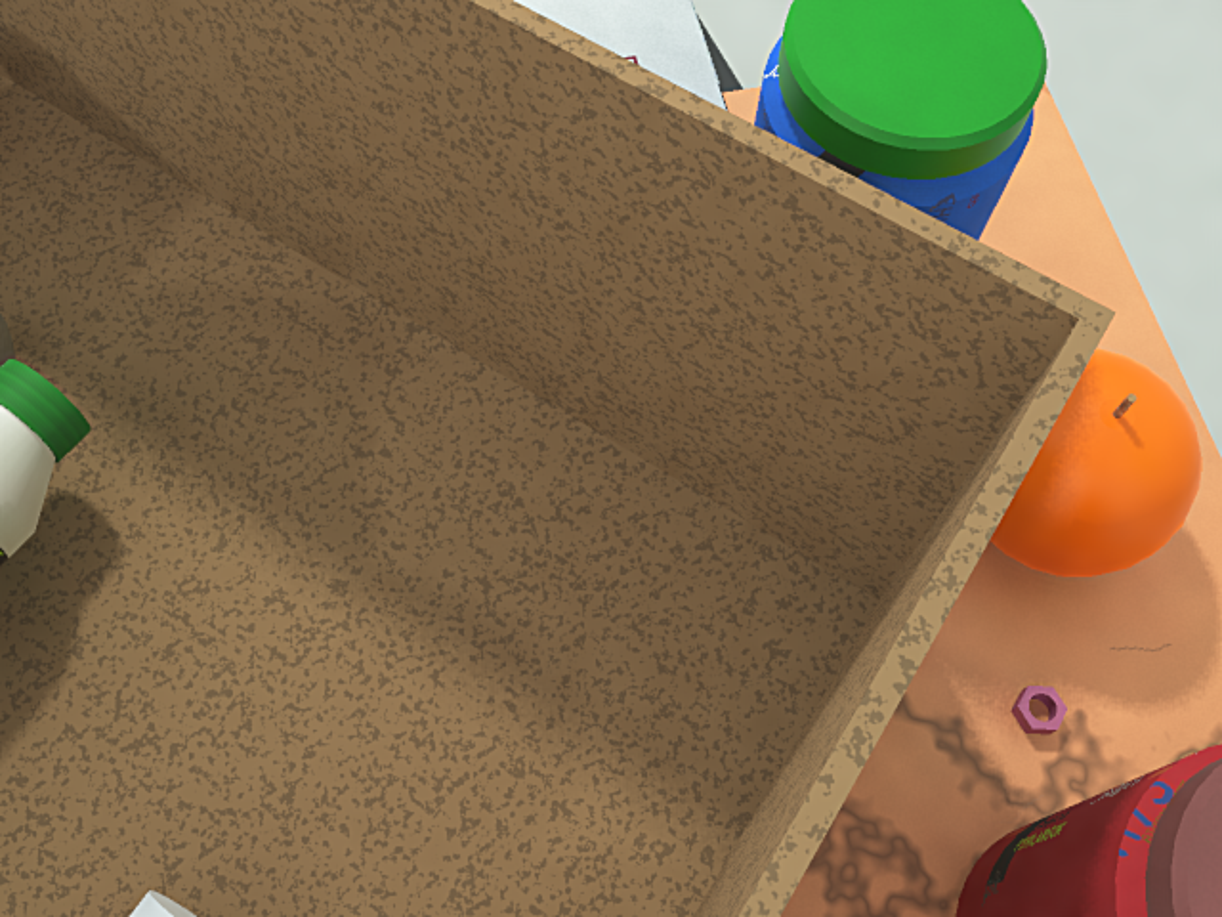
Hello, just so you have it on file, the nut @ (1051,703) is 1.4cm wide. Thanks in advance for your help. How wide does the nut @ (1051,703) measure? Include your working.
Real size = 1.4 cm (given)
Answer: 1.4 cm
